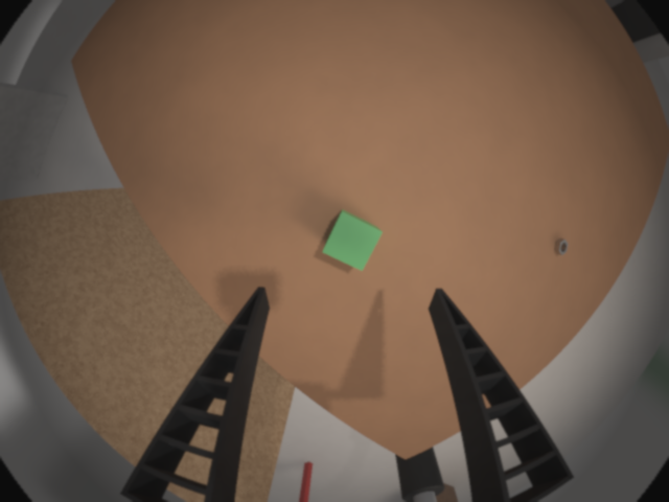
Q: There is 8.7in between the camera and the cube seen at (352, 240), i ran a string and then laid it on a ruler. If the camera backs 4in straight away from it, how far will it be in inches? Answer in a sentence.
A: That would be 12.7in.
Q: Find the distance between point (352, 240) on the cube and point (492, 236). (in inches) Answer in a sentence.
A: I get 7.1in.
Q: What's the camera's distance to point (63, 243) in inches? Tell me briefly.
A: 16.2in.
